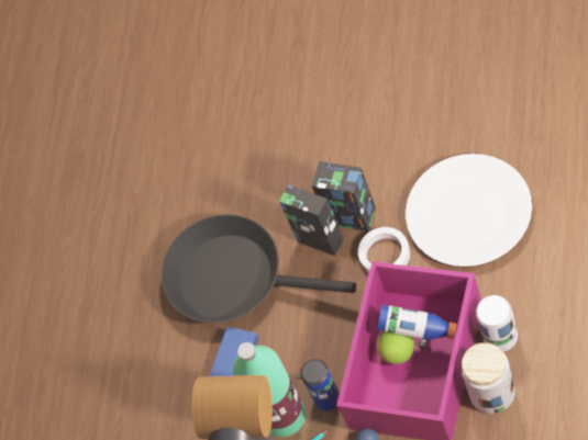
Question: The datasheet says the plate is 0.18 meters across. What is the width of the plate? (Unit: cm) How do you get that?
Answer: Actual span = 18.0 cm (given)
Answer: 18.0 cm
